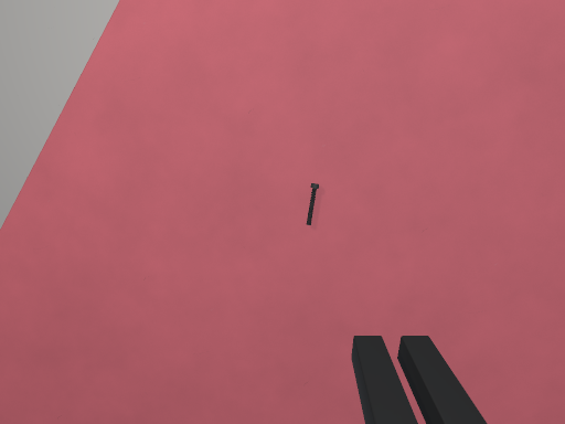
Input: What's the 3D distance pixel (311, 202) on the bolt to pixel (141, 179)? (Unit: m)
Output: 0.138
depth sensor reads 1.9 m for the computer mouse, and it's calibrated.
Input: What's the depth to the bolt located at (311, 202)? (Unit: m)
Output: 0.255
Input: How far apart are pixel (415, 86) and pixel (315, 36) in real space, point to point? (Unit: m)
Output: 0.082
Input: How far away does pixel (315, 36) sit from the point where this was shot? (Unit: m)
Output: 0.241
